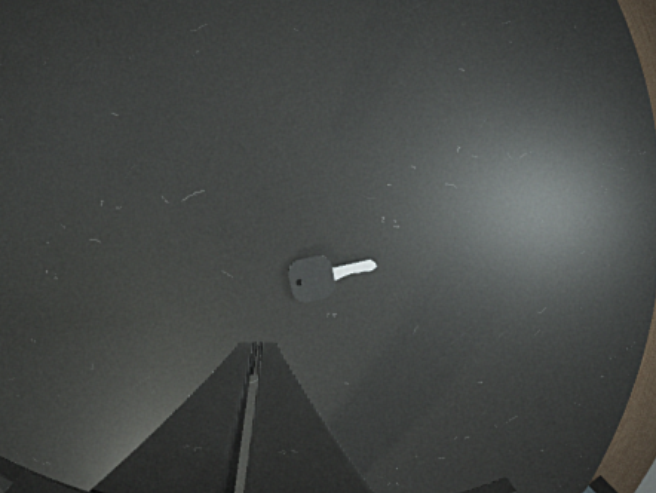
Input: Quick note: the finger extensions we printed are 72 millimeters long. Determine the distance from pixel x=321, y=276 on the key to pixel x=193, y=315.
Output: 82 millimeters.
